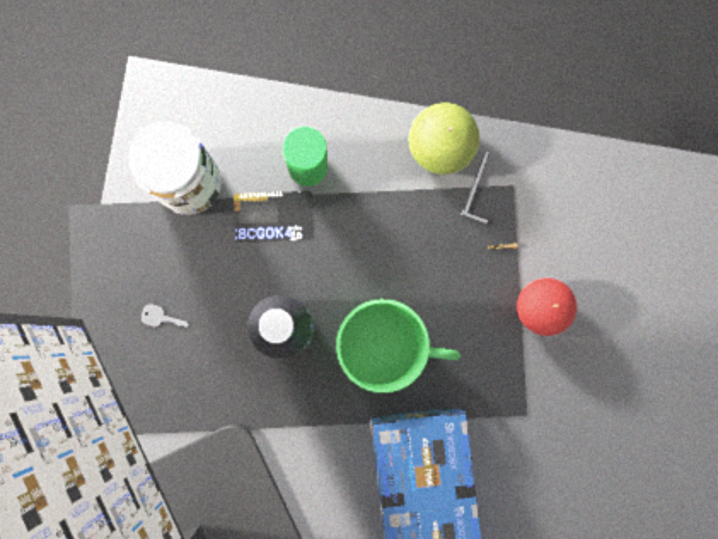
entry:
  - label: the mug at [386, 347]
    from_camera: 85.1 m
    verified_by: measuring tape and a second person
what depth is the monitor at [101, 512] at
55.4 cm
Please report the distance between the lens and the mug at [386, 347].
Roughly 85.1 cm. The 85.1 m figure must have the wrong number or unit.
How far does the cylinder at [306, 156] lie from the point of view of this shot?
78.4 cm
